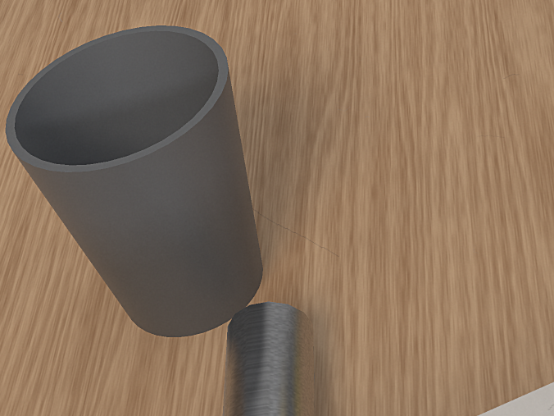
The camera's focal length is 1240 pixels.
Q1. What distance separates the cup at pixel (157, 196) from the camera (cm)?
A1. 36.1

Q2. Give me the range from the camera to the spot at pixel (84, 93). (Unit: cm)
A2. 40.6

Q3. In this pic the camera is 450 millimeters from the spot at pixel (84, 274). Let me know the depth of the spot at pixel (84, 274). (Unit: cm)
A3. 45

